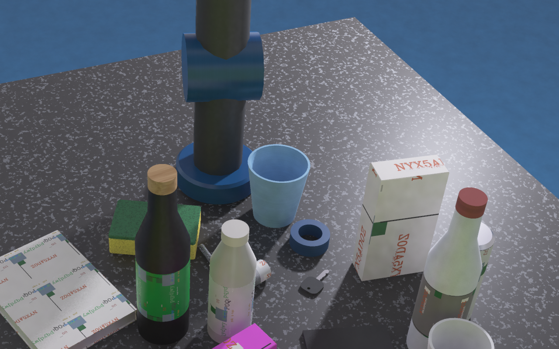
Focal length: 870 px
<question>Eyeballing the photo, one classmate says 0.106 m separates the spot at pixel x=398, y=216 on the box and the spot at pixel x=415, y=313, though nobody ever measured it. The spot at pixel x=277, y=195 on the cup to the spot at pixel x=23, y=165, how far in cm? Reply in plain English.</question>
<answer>Around 37.9 centimetres, point to point.</answer>
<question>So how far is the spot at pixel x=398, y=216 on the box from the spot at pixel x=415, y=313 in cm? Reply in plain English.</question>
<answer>Roughly 12.3 centimetres.</answer>
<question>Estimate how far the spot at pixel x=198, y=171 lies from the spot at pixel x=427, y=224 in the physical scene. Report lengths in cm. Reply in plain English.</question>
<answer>It's about 32.9 centimetres.</answer>
